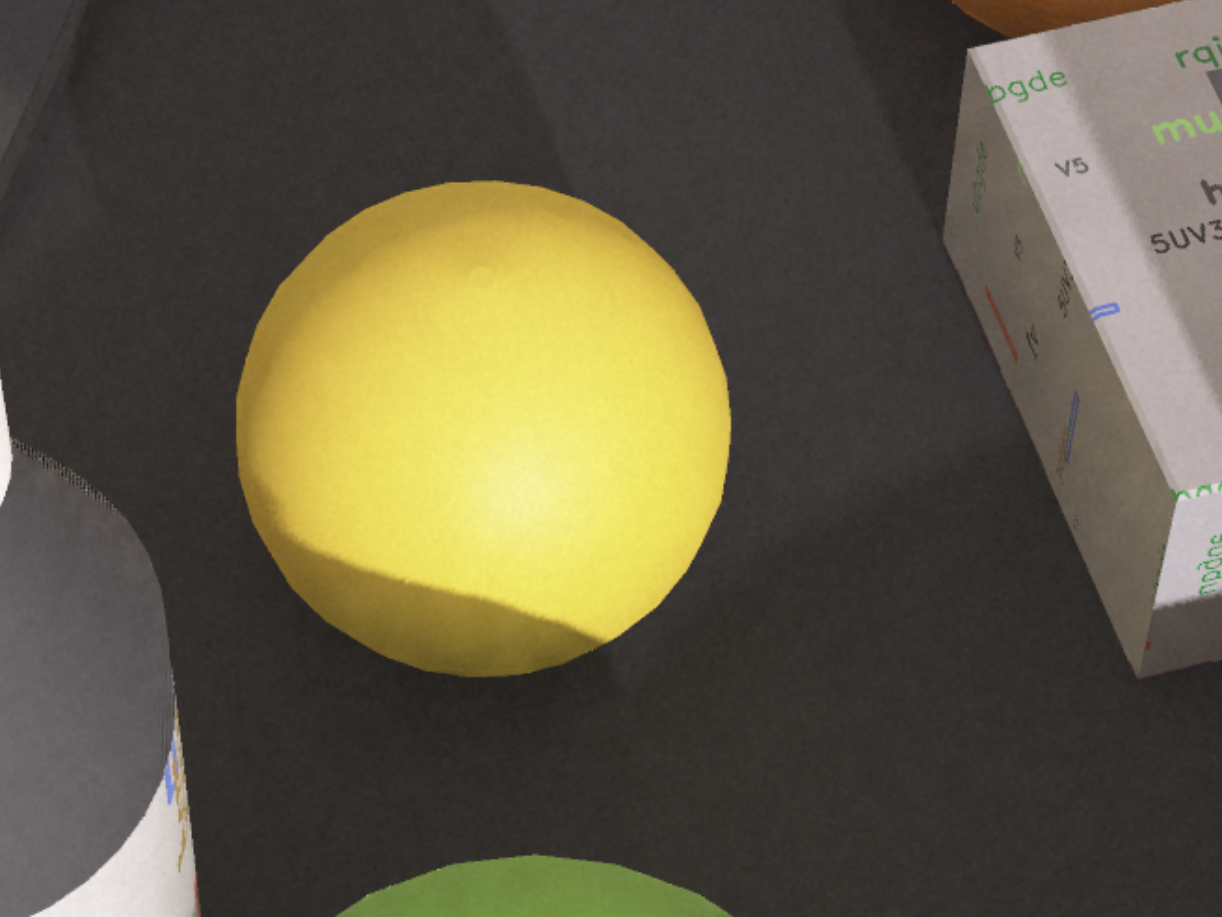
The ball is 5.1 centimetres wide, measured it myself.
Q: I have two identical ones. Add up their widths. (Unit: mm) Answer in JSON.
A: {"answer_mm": 102}
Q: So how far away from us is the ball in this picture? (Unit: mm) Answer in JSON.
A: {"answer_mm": 429}
